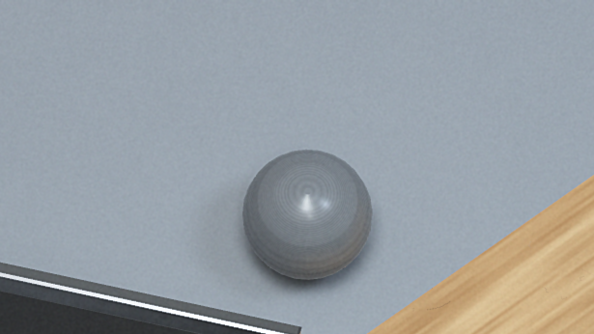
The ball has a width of 0.06 m.
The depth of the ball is 1.5 m.
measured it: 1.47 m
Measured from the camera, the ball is 1.47 m away.
